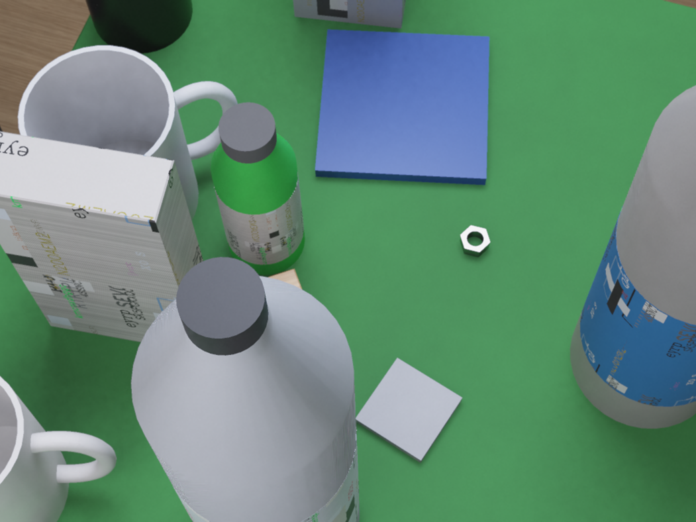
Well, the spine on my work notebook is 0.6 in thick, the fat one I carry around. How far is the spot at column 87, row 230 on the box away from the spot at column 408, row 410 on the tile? I get 8.7 in.
